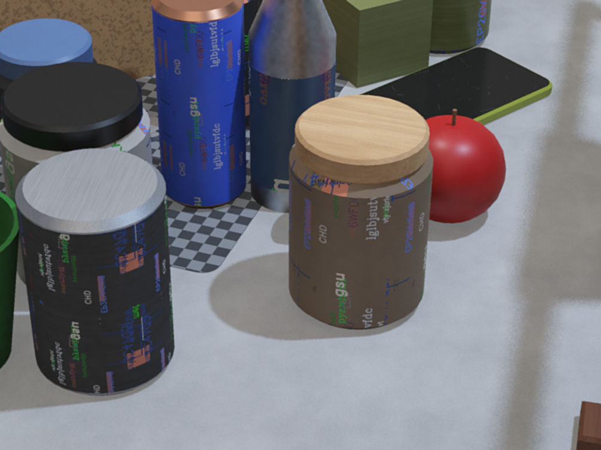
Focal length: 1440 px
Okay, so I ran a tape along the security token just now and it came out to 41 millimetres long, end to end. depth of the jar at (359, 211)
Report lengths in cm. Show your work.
Real span ≈ 12.8 cm
Opposite edges: (360, 329), (361, 95)
Span in pixels = √((361 − 360)² + (329 − 95)²) = 234 px
Distance = focal length × real span ÷ span in pixels = 1440 × 12.8 ÷ 234 = 78.8 cm
